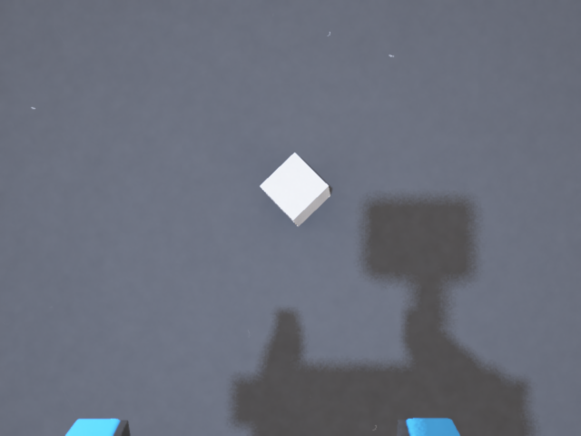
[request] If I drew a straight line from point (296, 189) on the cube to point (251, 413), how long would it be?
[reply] They're about 16.4 cm apart.
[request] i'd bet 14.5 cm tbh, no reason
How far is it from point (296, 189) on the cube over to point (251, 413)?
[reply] Somewhere around 16.4 cm.
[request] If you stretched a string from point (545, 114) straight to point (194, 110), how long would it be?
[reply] About 26.5 cm, straight-line.
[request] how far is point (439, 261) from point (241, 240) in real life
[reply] I'd say 14.7 cm.
